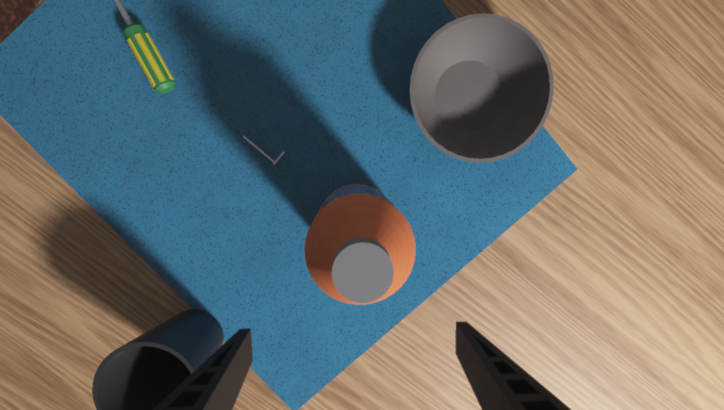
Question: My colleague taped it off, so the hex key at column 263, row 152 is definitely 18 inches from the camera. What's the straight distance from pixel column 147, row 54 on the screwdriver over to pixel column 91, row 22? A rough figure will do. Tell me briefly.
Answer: Straight line: 3 inches.

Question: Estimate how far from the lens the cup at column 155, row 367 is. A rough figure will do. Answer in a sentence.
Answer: It's 18 inches away.

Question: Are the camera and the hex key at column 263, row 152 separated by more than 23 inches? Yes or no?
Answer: no

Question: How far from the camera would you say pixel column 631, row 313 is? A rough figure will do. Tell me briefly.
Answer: 20 inches.

